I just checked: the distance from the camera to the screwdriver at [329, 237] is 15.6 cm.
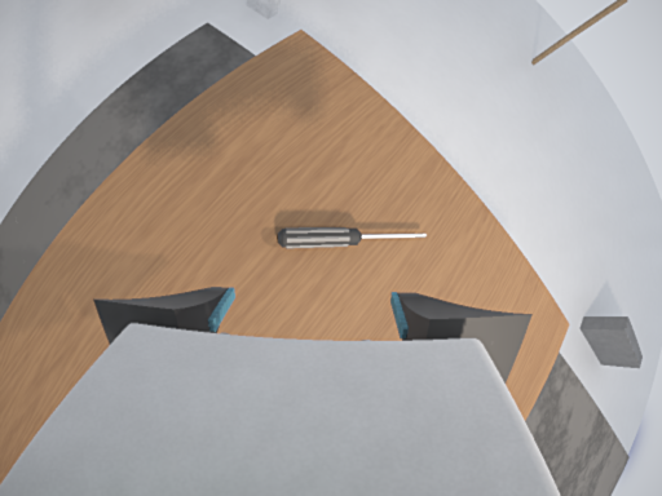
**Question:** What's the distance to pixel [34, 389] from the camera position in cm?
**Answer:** 10.4 cm

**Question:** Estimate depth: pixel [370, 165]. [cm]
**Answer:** 18 cm

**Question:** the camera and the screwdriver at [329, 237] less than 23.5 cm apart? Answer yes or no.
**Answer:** yes

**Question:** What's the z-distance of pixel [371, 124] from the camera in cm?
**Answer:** 18.5 cm

